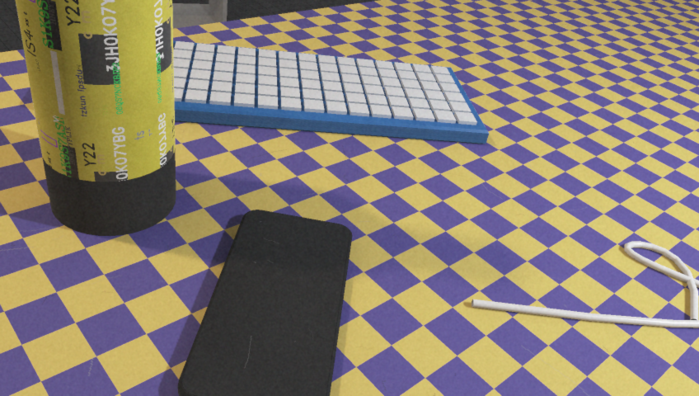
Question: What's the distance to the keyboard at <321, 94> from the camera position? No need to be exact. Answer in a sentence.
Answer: It's 52 cm away.

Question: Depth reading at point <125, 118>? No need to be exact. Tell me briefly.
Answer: Approximately 32 cm.

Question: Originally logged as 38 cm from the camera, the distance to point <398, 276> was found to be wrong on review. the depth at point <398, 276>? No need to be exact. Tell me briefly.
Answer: Depth: 37 cm.

